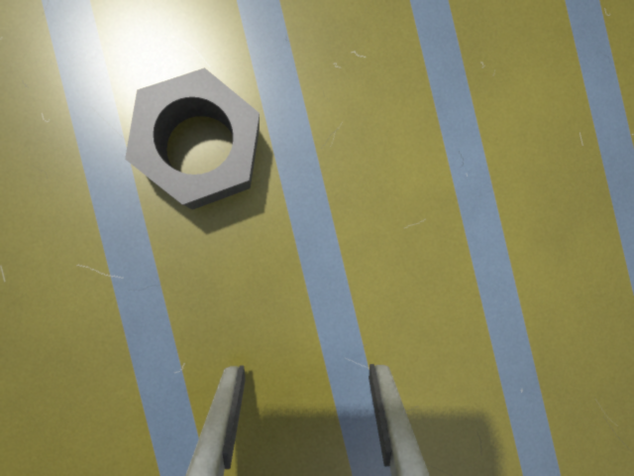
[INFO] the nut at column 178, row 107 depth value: 11.7 centimetres
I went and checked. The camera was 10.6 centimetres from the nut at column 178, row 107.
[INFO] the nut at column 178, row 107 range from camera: 10.6 centimetres
